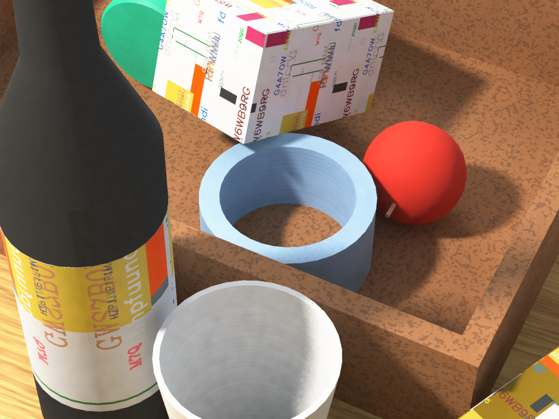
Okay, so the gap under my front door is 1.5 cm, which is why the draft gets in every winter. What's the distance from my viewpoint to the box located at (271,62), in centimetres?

72.2 cm

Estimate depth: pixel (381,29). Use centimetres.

78.7 cm

